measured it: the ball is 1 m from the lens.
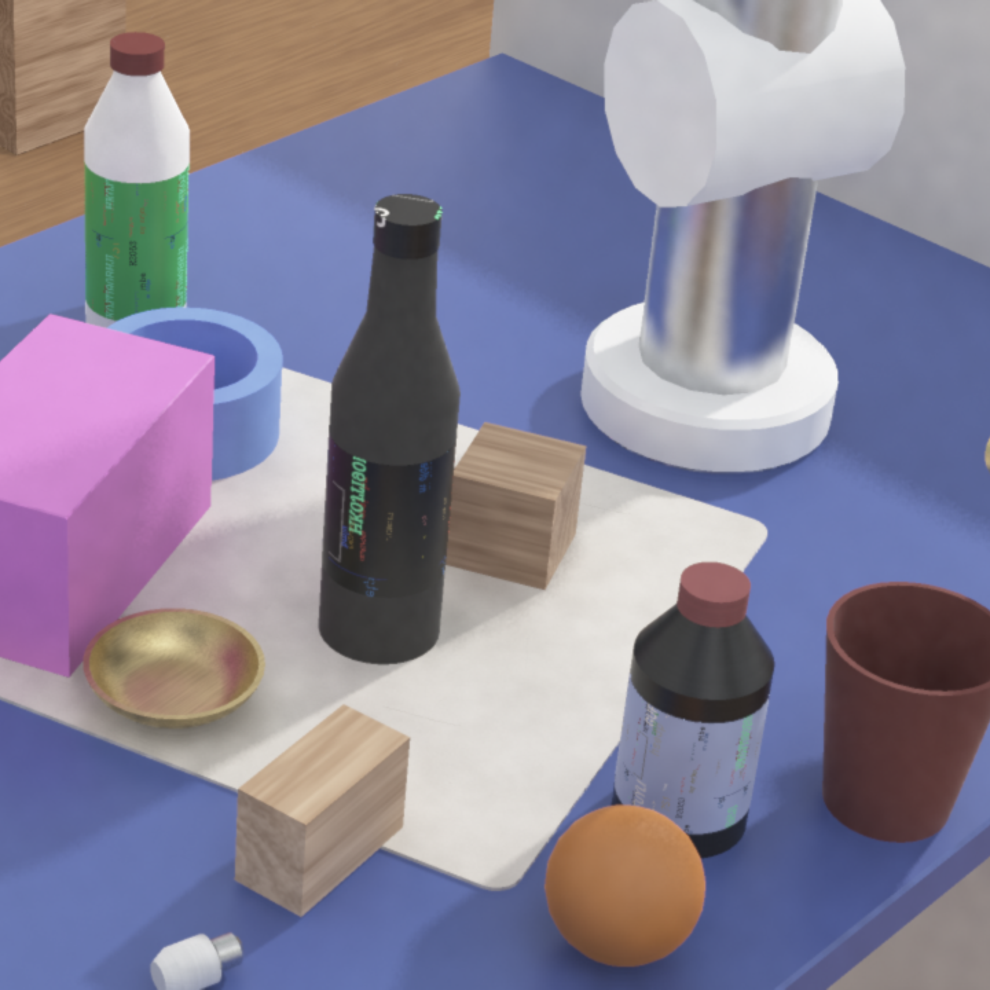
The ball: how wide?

0.062 m

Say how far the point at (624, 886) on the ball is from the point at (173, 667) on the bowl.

0.267 m

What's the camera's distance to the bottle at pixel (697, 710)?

1.05 m

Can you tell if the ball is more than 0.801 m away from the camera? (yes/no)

yes

